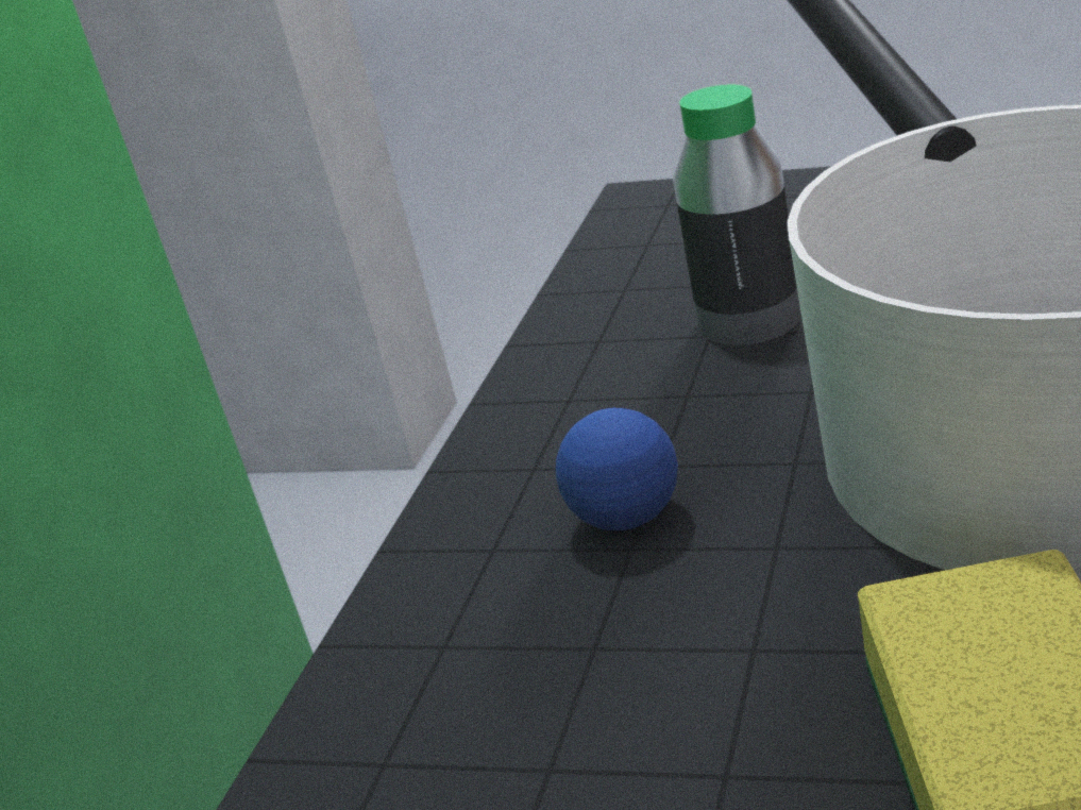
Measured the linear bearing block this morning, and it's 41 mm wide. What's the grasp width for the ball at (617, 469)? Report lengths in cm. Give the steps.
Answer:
Depth ≈ 46.9 cm
Edge pixels: (556, 469), (676, 469)
Size in pixels = 676 − 556 = 120 px
Focal length ≈ 1370 px
True size = depth × size in pixels ÷ focal length = 46.9 × 120 ÷ 1370 = 4.1 cm
